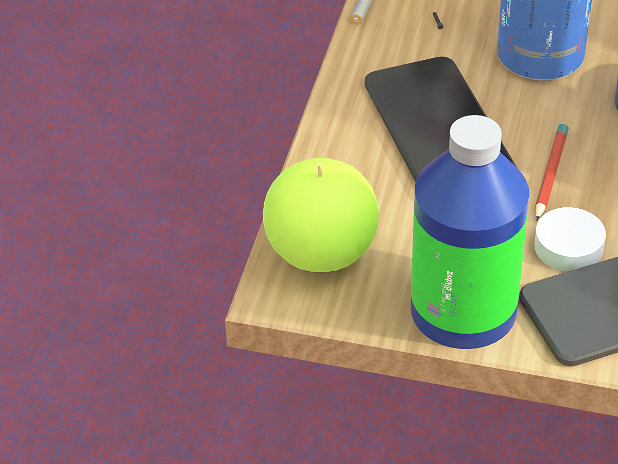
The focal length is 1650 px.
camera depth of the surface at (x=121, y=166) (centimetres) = 216.8
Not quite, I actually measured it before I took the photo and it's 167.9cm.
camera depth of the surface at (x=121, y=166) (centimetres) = 167.9
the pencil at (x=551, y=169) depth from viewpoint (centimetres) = 89.5
